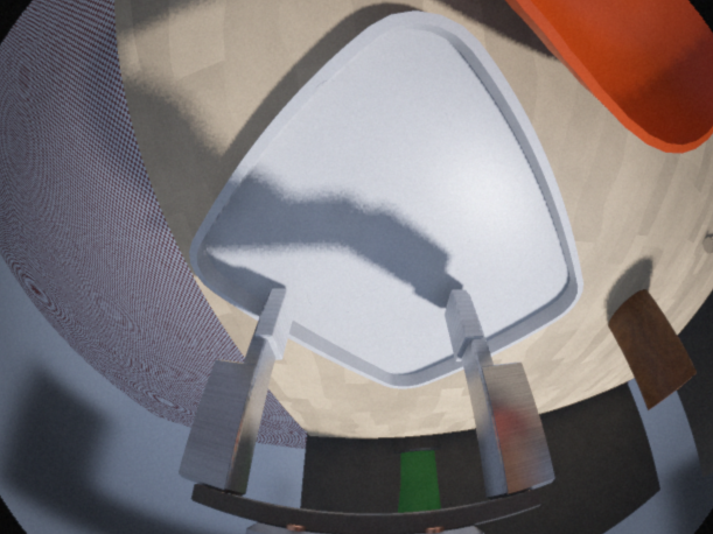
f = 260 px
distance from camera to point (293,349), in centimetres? 15.6 centimetres
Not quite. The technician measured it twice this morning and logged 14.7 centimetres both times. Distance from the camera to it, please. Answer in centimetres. 14.7 centimetres
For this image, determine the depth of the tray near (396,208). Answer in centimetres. 8.5 centimetres
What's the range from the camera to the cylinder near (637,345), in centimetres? 9.9 centimetres
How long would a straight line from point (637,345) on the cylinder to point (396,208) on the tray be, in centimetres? 19.1 centimetres
